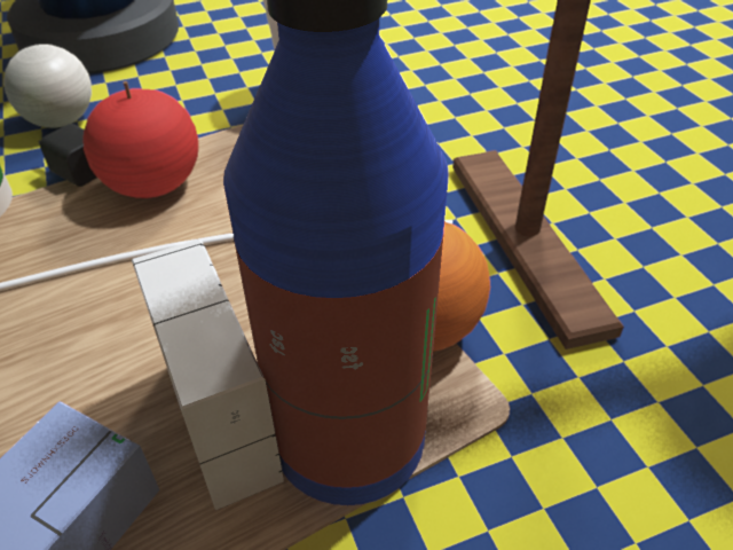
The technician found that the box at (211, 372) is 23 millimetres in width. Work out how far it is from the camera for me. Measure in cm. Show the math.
True size ~ 2.3 cm (your figure)
Opposite edges: (173, 385), (254, 358)
Size in pixels = sqrt((254 - 173)**2 + (385 - 358)**2) = 85 px
Focal length ~ 680 px
Depth = focal length * true size / size in pixels = 680 * 2.3 / 85 = 18.4 cm
